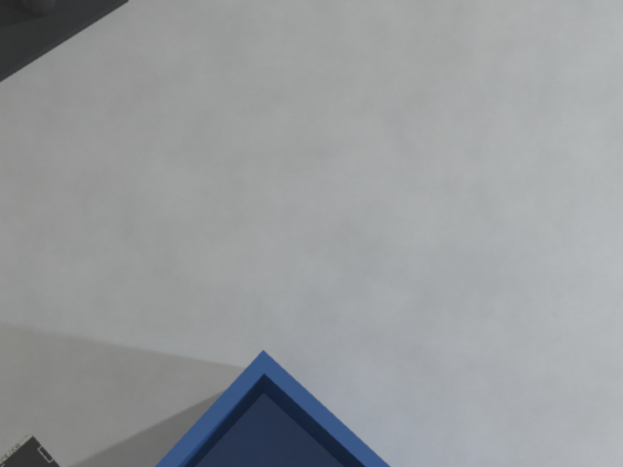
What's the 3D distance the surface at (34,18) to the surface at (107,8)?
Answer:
6 centimeters
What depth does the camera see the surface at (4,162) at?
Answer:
269 centimeters
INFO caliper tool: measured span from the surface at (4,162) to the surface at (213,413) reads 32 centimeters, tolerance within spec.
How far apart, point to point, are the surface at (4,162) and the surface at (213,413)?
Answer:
32 centimeters
